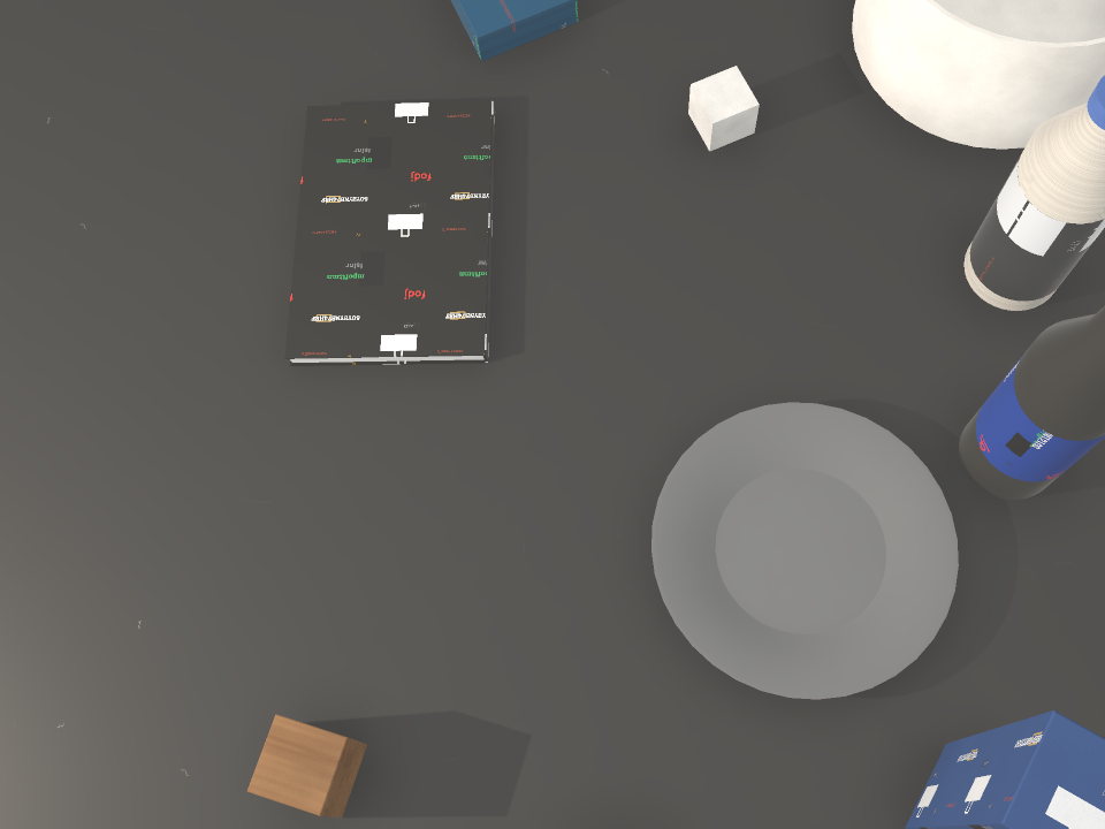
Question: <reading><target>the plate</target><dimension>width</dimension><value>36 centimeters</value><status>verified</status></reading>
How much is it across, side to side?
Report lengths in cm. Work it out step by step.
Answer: Actual span = 36.0 cm (given)
There's nothing to calculate: the width is 36.0 cm.
